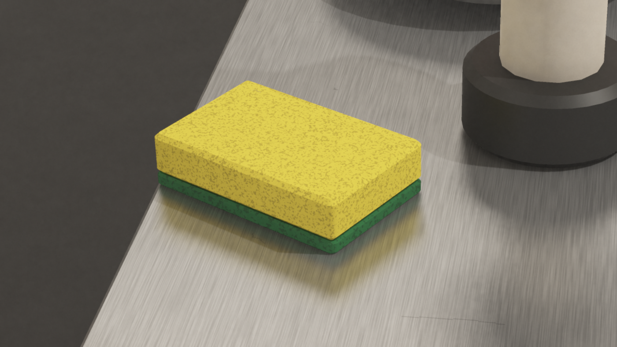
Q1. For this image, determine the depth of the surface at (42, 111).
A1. 2.387 m

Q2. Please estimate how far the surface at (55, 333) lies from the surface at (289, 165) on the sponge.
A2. 1.275 m

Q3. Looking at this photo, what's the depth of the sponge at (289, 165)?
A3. 0.709 m

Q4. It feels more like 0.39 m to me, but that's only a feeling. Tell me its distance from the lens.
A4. 0.709 m

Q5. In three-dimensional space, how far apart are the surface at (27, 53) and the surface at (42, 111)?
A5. 0.185 m

